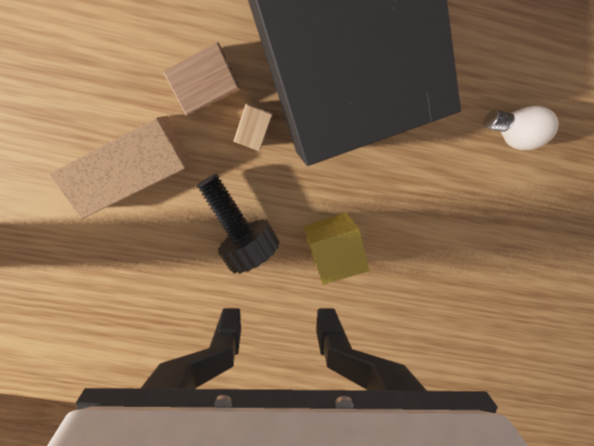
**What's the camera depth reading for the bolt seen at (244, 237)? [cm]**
24.7cm

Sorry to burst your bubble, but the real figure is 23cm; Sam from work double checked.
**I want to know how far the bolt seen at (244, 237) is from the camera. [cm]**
23cm

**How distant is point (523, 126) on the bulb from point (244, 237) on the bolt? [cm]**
20.4cm

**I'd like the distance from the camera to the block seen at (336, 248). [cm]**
23.5cm

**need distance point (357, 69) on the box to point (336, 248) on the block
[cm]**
11.7cm

